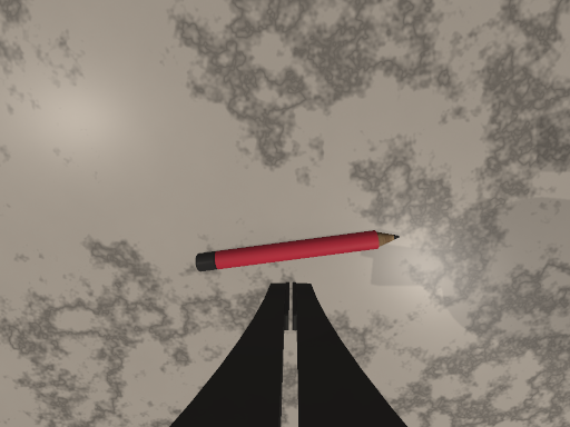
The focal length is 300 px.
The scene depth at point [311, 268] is 18 centimeters.
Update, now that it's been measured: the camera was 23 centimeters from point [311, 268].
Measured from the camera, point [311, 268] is 23 centimeters away.
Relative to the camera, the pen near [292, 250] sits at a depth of 21 centimeters.
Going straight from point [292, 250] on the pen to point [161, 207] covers 10 centimeters.
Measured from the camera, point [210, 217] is 22 centimeters away.
